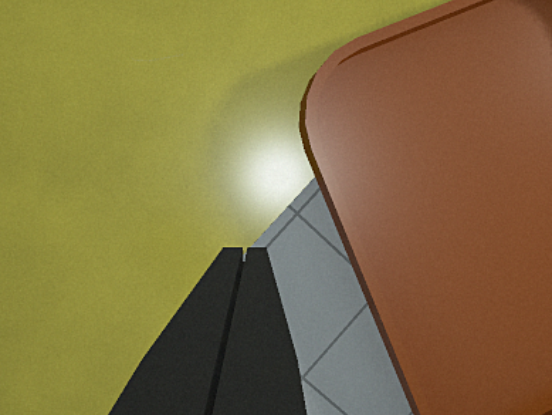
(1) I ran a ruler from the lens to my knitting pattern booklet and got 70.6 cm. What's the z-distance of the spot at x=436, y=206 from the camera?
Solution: I'd estimate 17.1 cm.
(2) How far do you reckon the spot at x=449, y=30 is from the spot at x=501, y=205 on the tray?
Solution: approx 7.7 cm
